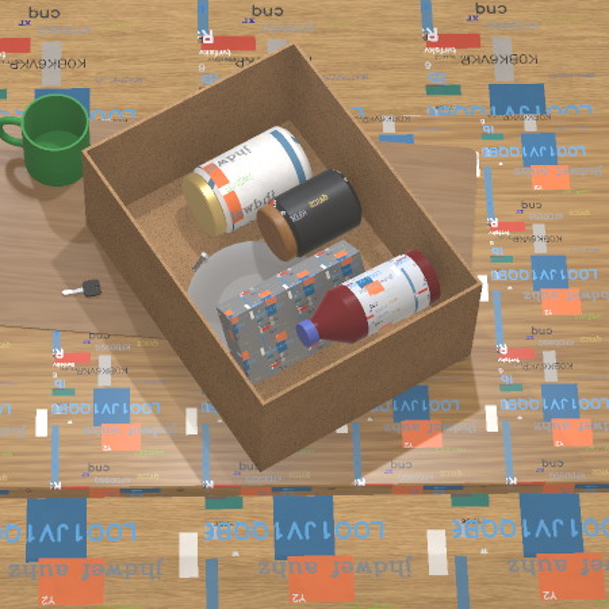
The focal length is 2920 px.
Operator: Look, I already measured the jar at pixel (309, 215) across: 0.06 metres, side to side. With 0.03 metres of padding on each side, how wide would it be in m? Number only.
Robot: 0.12
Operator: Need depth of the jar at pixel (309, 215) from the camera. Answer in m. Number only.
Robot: 2.73
